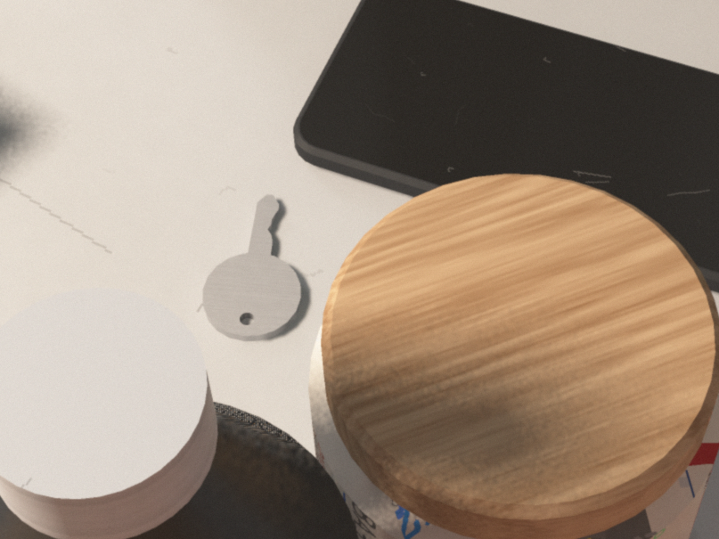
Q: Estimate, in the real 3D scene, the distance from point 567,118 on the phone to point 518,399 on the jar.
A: Approx. 181 mm
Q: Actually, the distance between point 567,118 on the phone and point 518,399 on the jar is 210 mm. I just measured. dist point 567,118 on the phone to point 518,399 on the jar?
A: 210 mm
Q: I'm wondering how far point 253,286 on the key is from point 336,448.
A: Approx. 155 mm
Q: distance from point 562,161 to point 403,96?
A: Approx. 59 mm
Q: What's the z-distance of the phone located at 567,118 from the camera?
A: Approx. 549 mm
